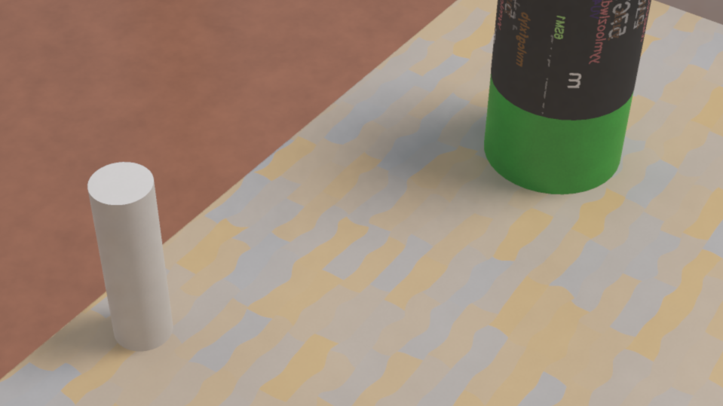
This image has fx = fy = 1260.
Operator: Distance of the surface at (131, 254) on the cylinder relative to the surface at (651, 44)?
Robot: about 0.303 m
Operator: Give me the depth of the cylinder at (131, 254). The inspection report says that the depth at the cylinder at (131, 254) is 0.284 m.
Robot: 0.284 m
